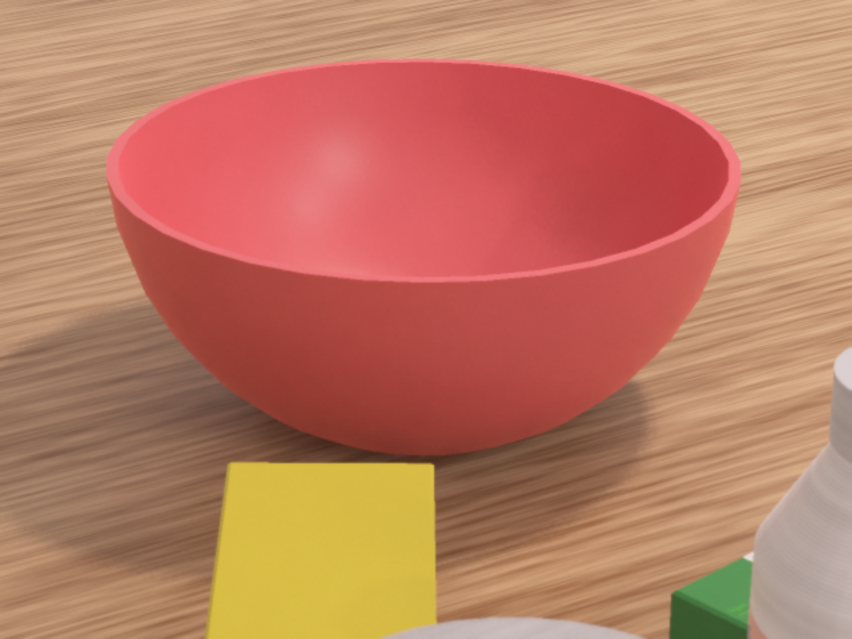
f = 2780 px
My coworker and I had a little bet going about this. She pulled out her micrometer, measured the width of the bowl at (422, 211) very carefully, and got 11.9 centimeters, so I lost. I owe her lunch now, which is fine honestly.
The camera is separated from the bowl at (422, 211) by 64.3 centimeters.
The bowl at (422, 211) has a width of 11.9 centimeters.
